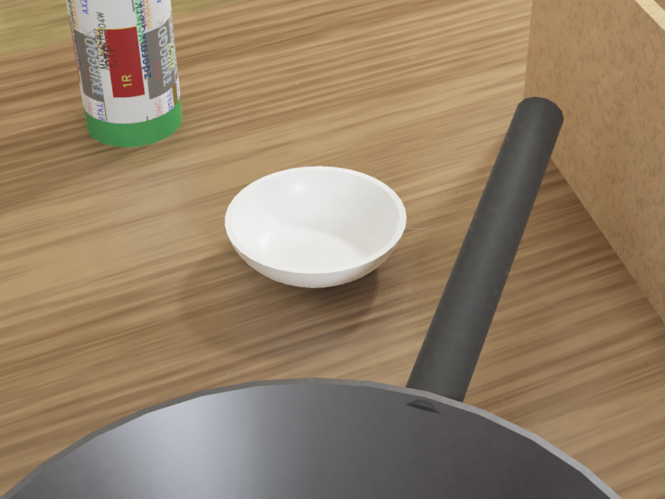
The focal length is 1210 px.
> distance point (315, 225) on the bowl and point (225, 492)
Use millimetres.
178
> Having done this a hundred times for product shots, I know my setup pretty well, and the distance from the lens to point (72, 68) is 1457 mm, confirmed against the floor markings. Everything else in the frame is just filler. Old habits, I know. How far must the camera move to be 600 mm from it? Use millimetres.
857
